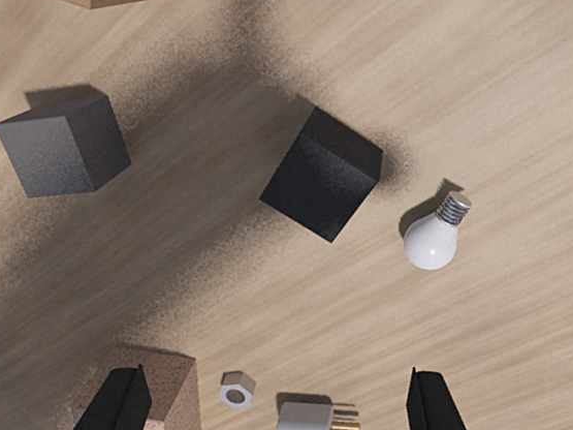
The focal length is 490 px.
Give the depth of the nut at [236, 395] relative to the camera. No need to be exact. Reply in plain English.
12 in or so.
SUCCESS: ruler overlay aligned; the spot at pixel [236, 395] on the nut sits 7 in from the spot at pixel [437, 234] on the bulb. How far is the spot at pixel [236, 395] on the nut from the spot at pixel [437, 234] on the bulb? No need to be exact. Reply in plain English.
The stated value is 7 in.
